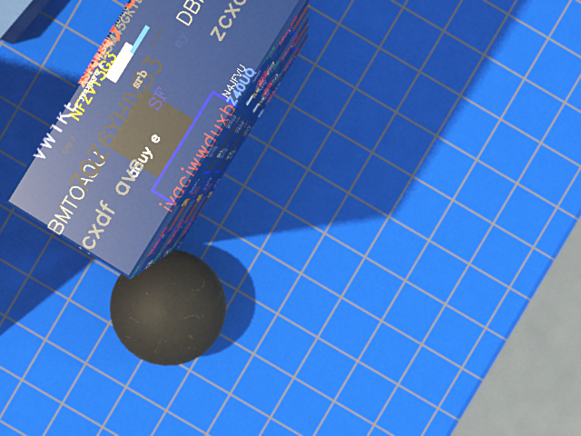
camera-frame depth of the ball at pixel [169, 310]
Approx. 0.641 m.
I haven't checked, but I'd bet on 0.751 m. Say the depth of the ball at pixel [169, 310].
Approx. 0.641 m.
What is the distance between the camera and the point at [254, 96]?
Approx. 0.552 m.
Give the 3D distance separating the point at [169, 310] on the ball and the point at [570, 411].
Approx. 1.015 m.
